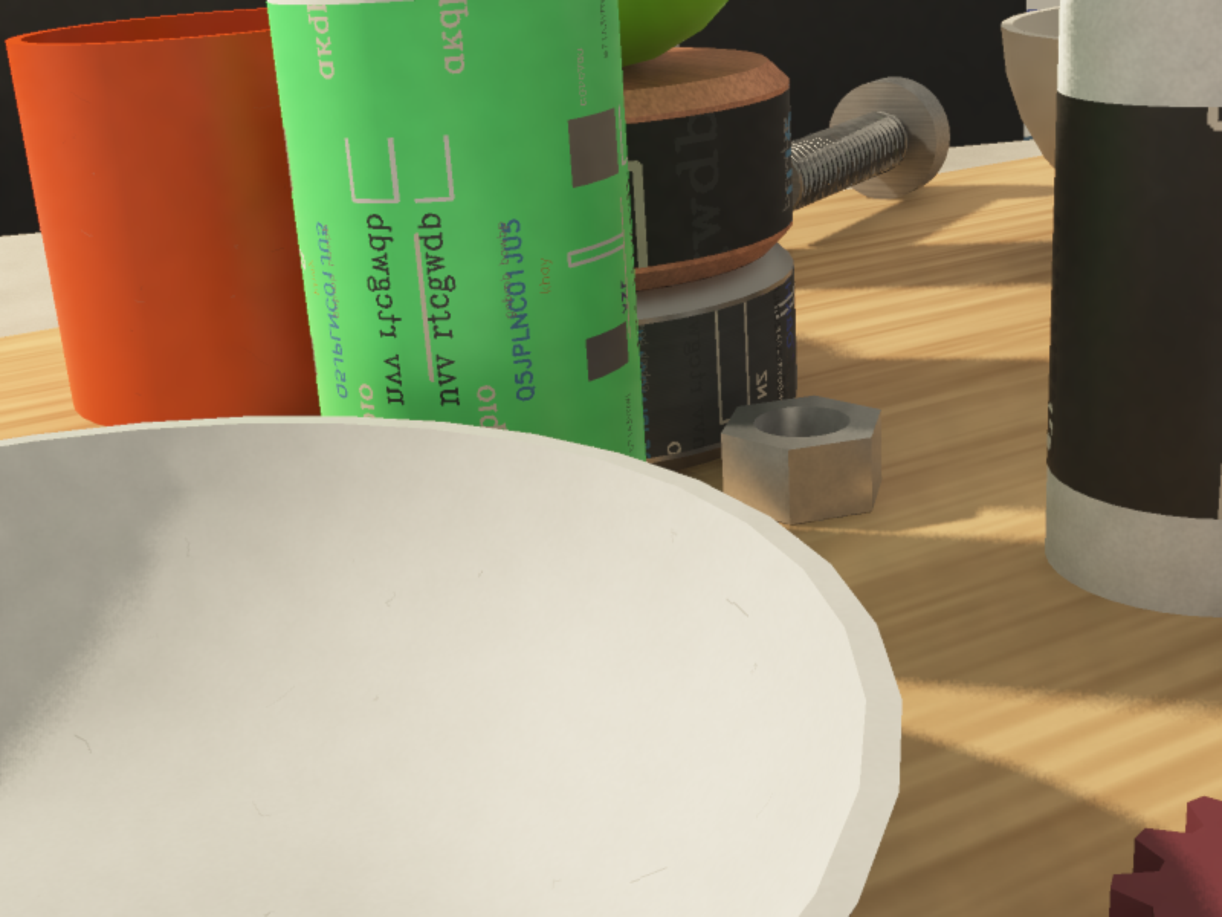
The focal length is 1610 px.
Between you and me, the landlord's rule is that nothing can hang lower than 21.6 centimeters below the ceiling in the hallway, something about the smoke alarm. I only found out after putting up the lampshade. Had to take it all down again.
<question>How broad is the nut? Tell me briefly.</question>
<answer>2.7 centimeters or so.</answer>
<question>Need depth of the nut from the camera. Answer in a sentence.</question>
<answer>I'd estimate 26.8 centimeters.</answer>
